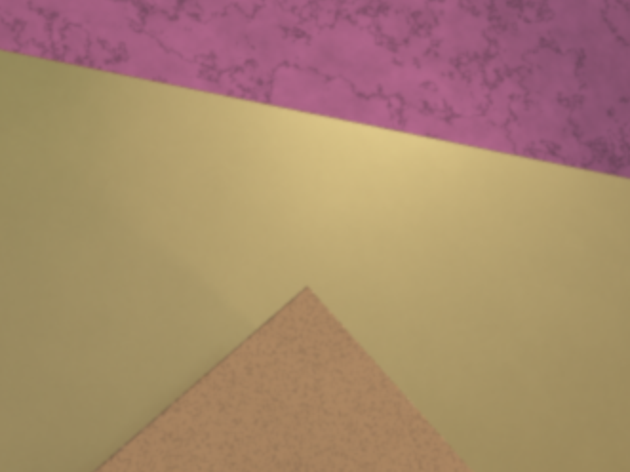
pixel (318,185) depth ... 0.387 m.
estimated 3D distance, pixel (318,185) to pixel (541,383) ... 0.145 m.
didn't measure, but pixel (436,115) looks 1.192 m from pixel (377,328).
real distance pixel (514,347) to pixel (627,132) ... 1.512 m.
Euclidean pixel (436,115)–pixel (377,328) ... 1.292 m.
